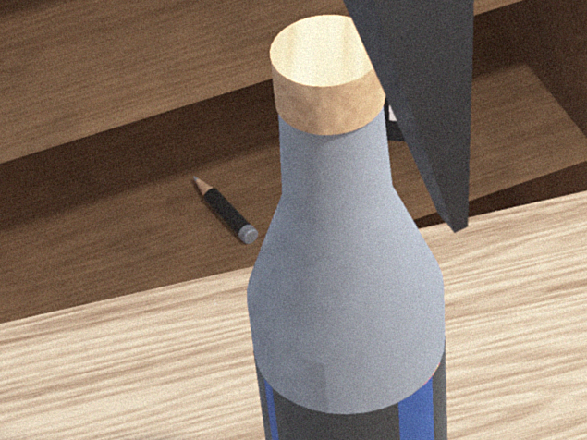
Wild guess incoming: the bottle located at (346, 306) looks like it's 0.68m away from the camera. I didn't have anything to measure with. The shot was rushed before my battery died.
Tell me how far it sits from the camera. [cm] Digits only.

49.8

